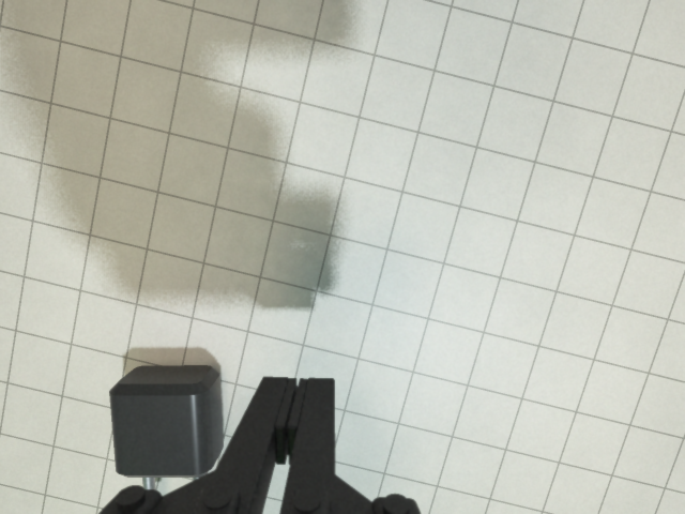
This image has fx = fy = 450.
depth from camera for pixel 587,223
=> 16.7 centimetres
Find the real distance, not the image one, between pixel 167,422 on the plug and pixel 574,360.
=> 15.2 centimetres
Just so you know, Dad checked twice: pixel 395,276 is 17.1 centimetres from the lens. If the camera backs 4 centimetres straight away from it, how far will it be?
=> 21.1 centimetres
